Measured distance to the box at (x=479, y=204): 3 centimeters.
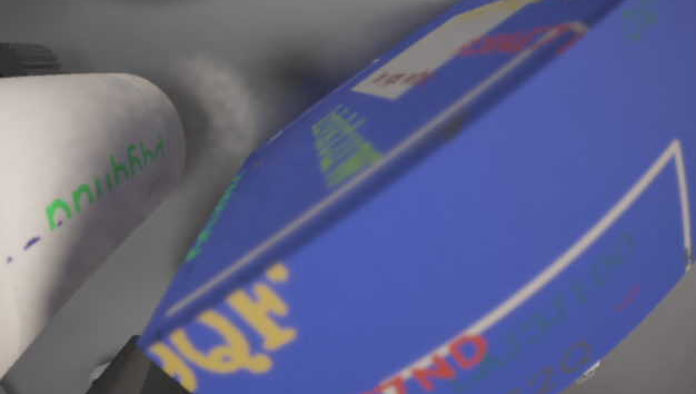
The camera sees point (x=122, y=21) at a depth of 10 centimeters.
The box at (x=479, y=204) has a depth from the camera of 3 centimeters.
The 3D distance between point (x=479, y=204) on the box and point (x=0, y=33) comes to 18 centimeters.
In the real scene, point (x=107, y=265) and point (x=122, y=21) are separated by 10 centimeters, point to point.
